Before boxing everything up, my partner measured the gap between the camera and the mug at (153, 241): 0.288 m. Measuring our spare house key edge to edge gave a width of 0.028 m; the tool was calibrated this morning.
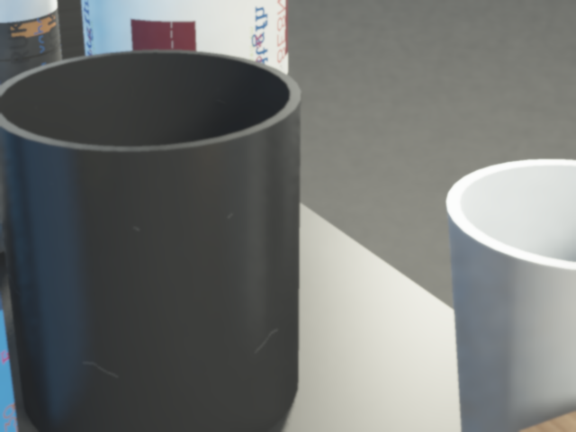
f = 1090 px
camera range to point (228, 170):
0.287 m
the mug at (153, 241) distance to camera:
0.288 m
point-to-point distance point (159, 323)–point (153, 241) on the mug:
0.025 m
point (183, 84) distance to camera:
0.359 m
